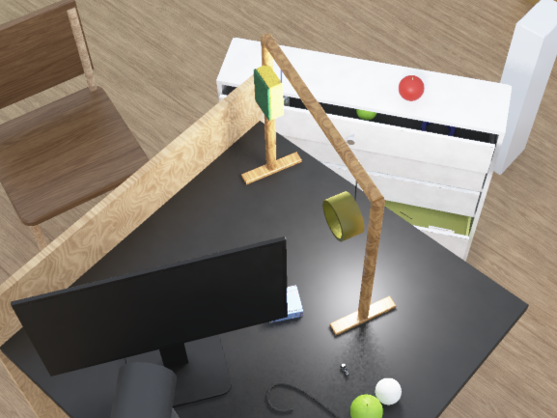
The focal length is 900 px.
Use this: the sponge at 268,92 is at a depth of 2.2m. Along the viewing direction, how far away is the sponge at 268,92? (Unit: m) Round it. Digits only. 2.2
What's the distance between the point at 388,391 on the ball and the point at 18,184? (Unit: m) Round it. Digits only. 1.6
